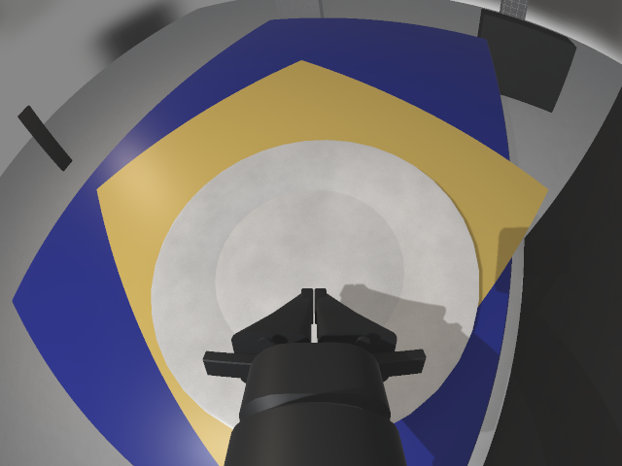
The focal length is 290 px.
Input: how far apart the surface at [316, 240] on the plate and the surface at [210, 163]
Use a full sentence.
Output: The surface at [316, 240] on the plate and the surface at [210, 163] are 16 centimeters apart.
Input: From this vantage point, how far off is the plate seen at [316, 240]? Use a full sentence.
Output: The depth of the plate seen at [316, 240] is 22 centimeters.
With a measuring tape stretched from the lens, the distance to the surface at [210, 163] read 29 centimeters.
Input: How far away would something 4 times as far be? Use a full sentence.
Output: It works out to 116 centimeters.
